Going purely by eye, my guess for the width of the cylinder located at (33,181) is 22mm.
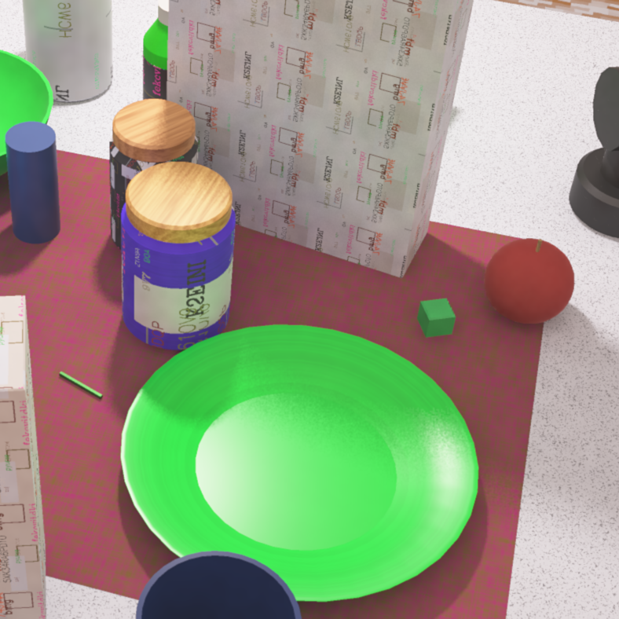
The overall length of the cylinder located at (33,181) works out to 93mm.
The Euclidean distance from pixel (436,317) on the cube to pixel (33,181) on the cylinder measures 301mm.
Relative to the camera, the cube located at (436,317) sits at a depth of 927mm.
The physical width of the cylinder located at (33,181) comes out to 35mm.
